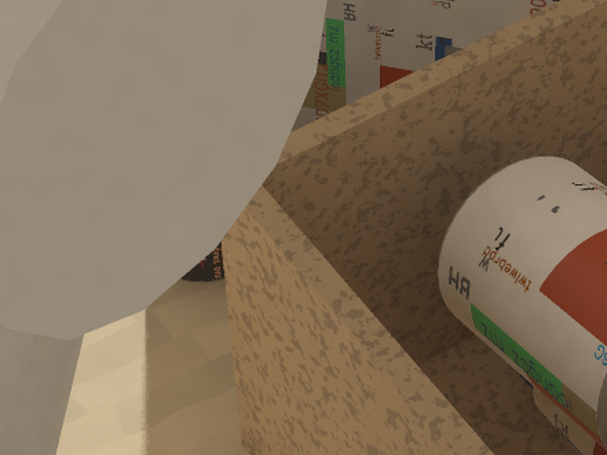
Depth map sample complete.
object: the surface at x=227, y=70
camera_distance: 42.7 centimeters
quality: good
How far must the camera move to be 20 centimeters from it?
22.7 centimeters
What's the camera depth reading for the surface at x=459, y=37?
89.7 centimeters
